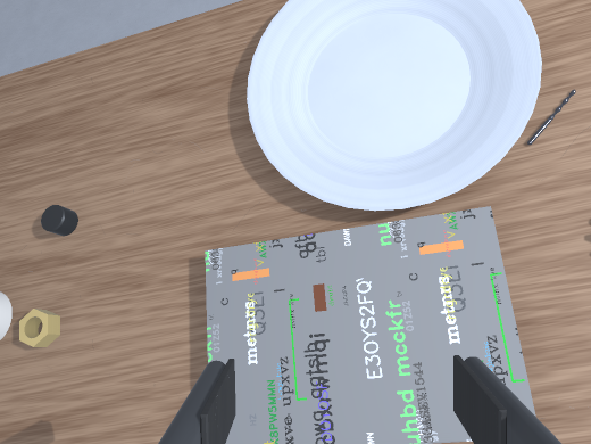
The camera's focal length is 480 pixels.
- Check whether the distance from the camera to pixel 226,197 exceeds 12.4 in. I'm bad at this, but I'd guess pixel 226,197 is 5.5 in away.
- yes
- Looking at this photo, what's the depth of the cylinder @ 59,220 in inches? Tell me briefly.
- Somewhere near 19.4 in.
